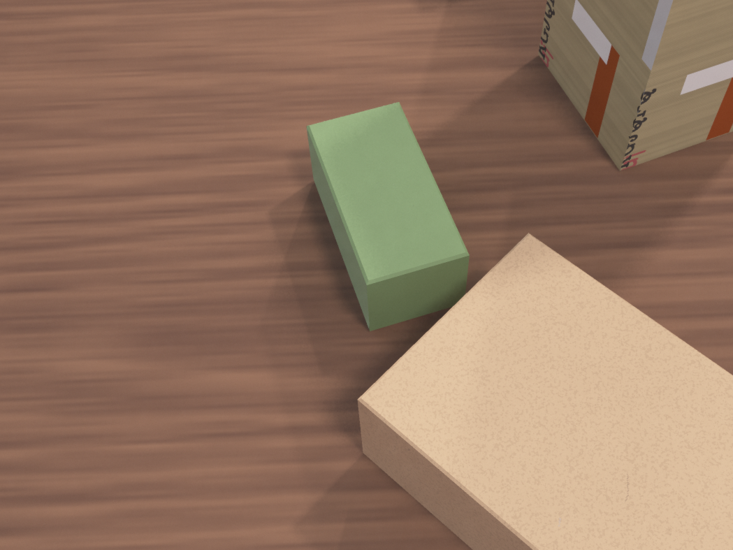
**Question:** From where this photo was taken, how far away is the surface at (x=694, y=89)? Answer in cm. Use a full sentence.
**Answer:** The range from the camera to the surface at (x=694, y=89) is 33.6 centimetres.

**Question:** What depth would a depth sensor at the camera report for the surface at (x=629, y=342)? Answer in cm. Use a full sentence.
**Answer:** Seen from the camera, the surface at (x=629, y=342) lies at a depth of 27.4 centimetres.

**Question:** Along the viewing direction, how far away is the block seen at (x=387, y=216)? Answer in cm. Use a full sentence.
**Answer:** The camera sees the block seen at (x=387, y=216) at a depth of 31.4 centimetres.

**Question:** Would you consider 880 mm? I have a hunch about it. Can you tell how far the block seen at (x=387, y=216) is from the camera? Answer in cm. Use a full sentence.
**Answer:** Seen from the camera, the block seen at (x=387, y=216) lies at a depth of 31.4 centimetres.

